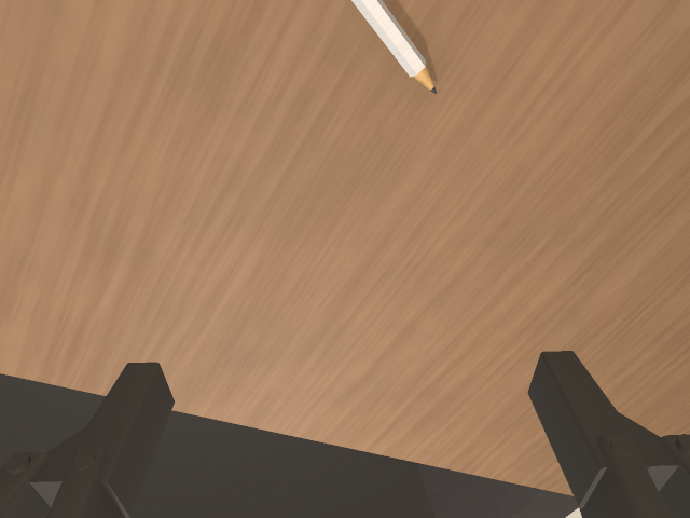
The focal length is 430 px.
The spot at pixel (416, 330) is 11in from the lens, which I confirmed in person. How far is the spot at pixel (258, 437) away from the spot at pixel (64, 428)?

19.2in

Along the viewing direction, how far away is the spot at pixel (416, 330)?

You said it's 11in.

